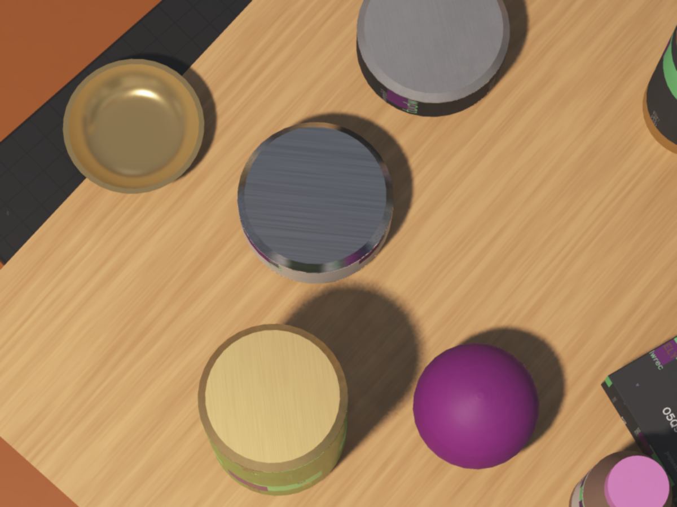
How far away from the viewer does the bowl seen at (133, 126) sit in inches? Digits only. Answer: 43.9
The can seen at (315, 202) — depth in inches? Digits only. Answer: 42.3
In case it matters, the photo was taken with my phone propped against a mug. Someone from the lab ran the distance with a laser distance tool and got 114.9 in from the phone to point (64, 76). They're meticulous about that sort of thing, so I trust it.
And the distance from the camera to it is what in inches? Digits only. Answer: 114.9
